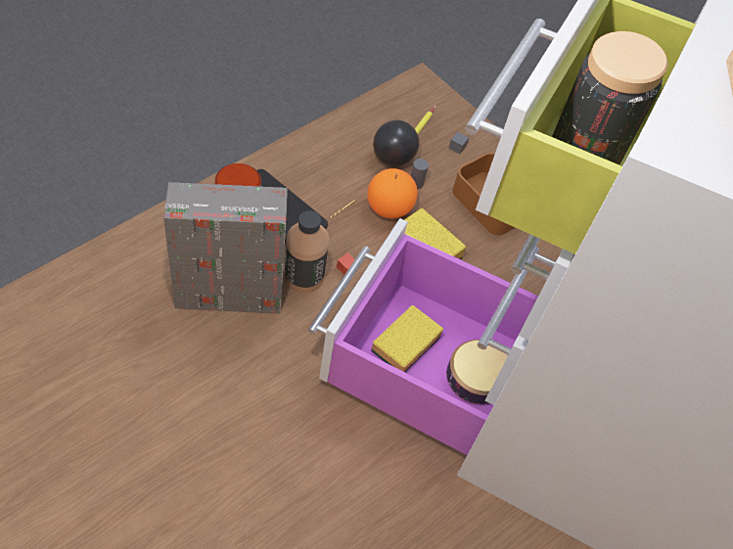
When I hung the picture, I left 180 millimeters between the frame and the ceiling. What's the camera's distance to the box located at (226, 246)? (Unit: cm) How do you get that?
True span ≈ 15.1 cm
Opposite edges: (167, 245), (283, 250)
Apparent span = √((283 - 167)² + (250 - 245)²) = 116 px
Focal length ≈ 880 px
Depth = focal length · true span / apparent span = 880 · 15.1 / 116 = 114.6 cm
